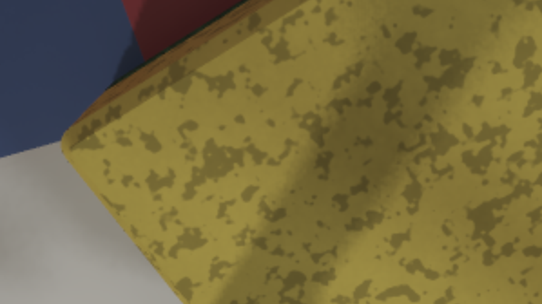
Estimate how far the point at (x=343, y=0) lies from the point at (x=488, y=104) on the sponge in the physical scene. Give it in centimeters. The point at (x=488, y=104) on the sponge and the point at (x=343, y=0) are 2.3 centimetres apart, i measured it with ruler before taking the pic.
2.3 centimetres

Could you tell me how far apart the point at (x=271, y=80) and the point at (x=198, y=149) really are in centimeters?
1.3 centimetres

